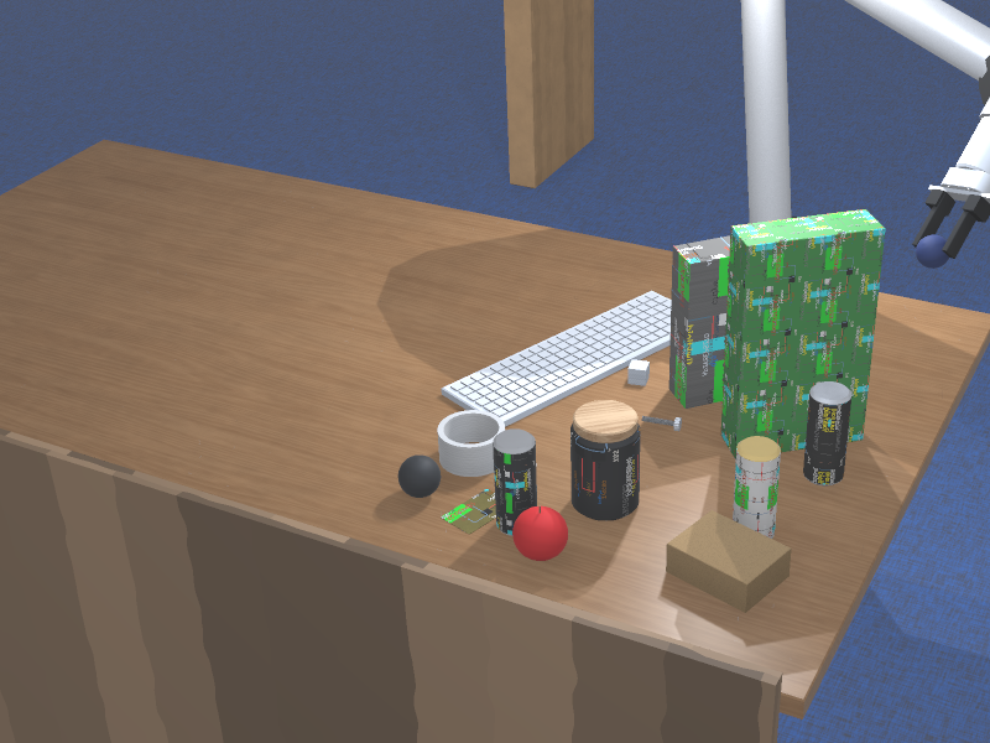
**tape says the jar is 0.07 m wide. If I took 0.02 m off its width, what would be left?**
0.05 m

